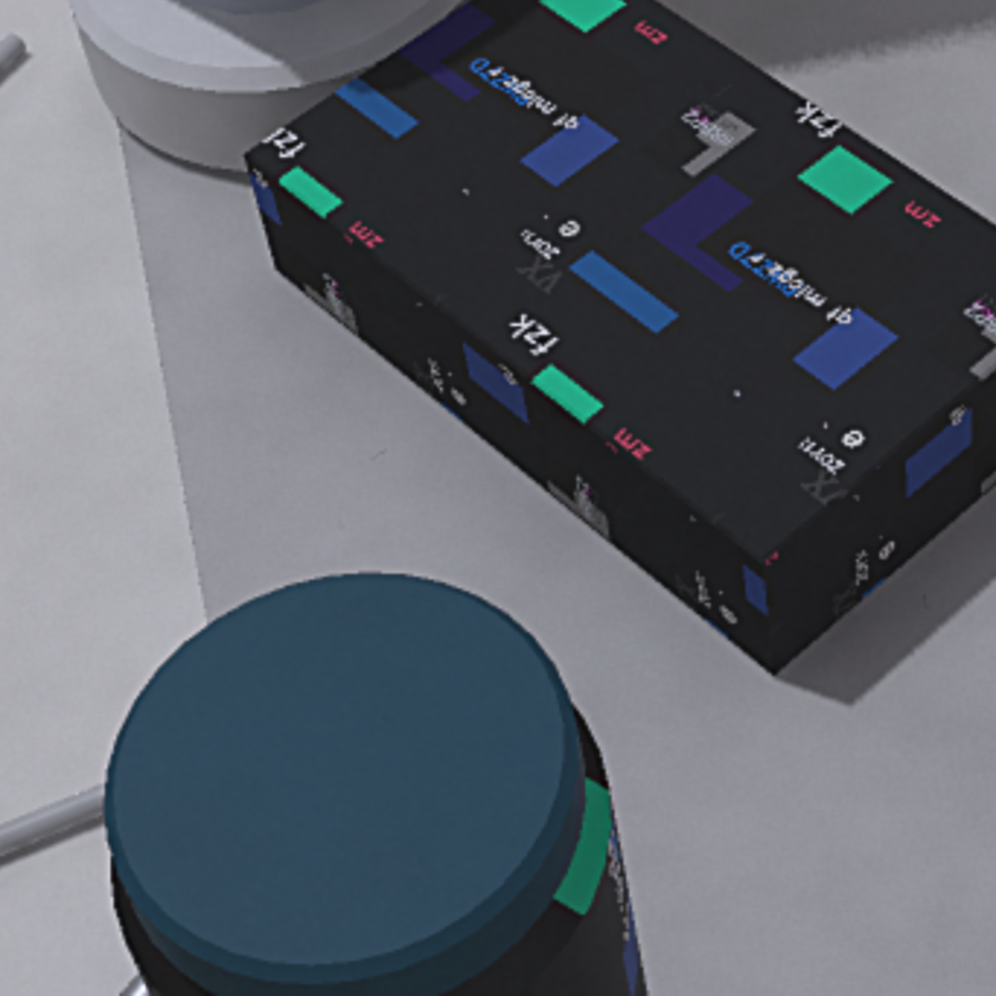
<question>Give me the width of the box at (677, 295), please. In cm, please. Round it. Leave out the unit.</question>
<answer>10</answer>
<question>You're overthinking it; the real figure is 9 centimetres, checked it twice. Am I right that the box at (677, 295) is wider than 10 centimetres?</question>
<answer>No</answer>
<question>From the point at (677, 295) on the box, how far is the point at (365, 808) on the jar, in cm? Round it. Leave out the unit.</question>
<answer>17</answer>
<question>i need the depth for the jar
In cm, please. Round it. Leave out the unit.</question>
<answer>36</answer>
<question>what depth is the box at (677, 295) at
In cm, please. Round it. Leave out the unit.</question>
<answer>52</answer>
